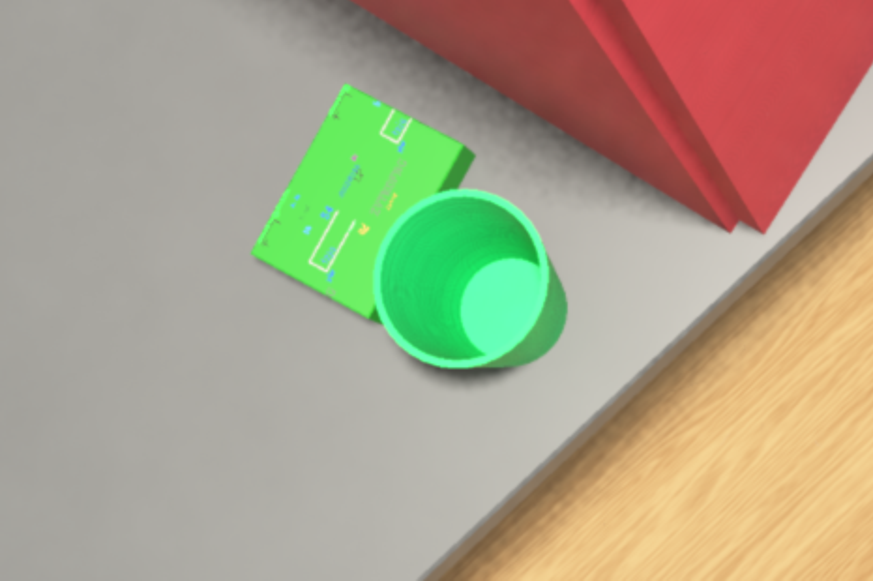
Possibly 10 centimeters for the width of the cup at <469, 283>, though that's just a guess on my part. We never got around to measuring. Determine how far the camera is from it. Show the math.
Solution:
True size ≈ 8.2 cm
Edges: (373, 278), (559, 278)
Size in pixels = 559 − 373 = 186 px
Focal length ≈ 2130 px
Depth = focal length × true size ÷ size in pixels = 2130 × 8.2 ÷ 186 = 93.9 cm
